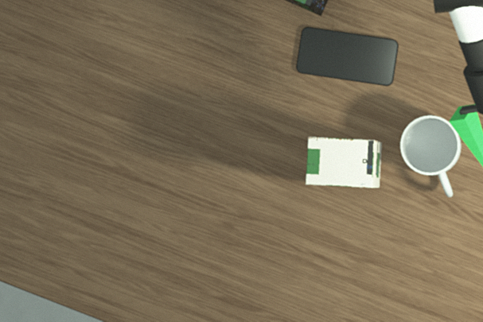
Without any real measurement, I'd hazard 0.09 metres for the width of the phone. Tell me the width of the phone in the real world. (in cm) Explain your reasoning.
Distance from the camera ≈ 318.4 cm
Endpoints: (343, 79), (350, 32)
Size in the image = √((350 - 343)² + (79 - 32)²) = 48 px
Focal length ≈ 2190 px
True size = distance from the camera · size in the image / focal length = 318.4 · 48 / 2190 = 7.0 cm
